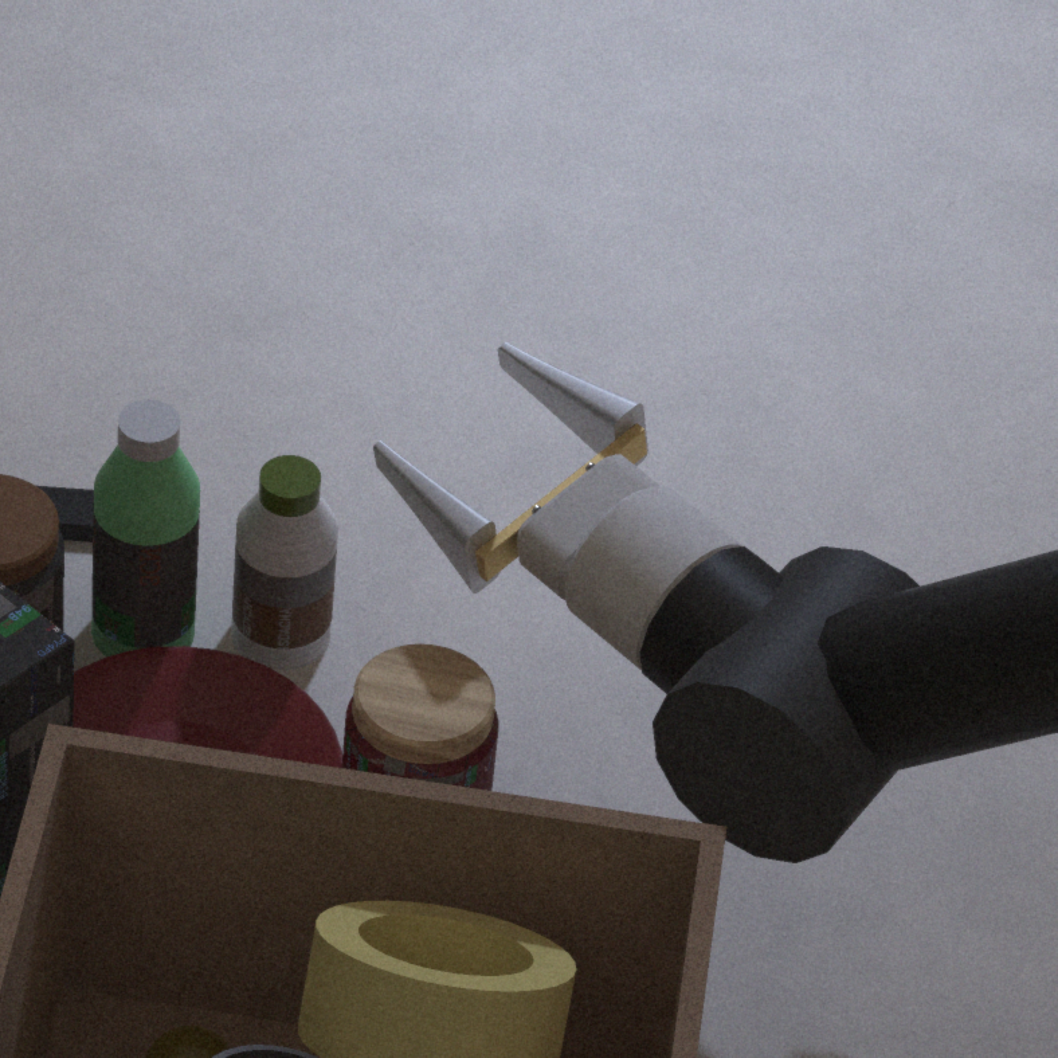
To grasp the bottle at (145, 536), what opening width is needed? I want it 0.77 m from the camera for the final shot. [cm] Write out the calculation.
Distance from the camera ~ 225.0 cm
Endpoints: (93, 527), (197, 528)
Apparent size = sqrt((197 - 93)**2 + (528 - 527)**2) = 104 px
Focal length ~ 4640 px
Actual size = distance from the camera * apparent size / focal length = 225.0 * 104 / 4640 = 5.0 cm
